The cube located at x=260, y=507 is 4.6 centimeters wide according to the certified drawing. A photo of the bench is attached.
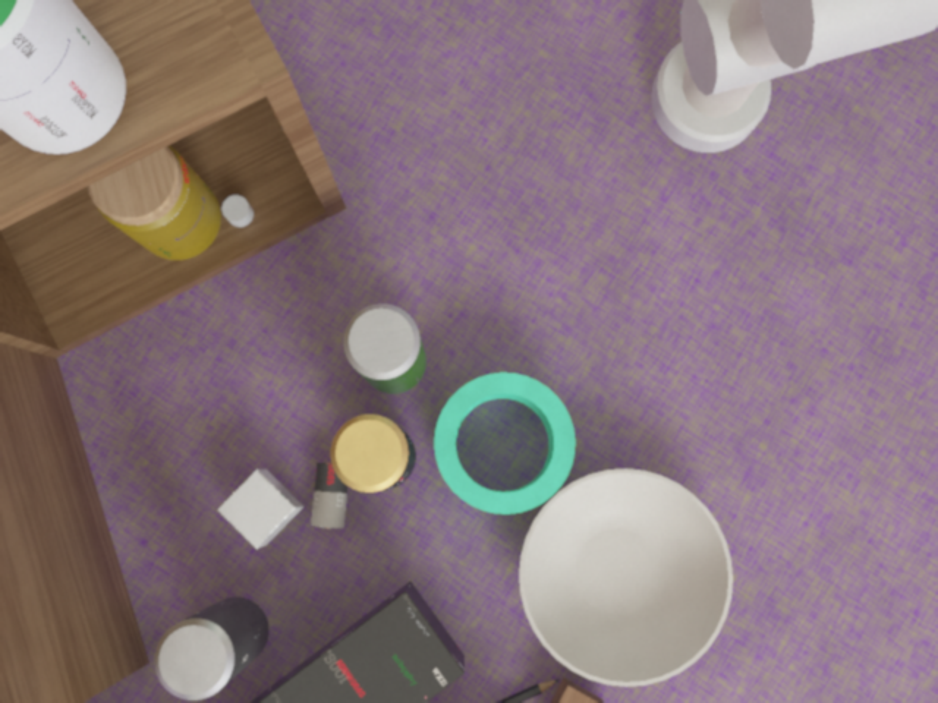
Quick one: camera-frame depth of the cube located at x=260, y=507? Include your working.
Physical span = 4.6 cm (your figure)
Opposite edges: (238, 529), (282, 486)
Span in pixels = sqrt((282 - 238)^2 + (529 - 486)^2) = 62 px
Focal length ≈ 1020 px
Depth = focal length * physical span / span in pixels = 1020 * 4.6 / 62 = 75.7 cm
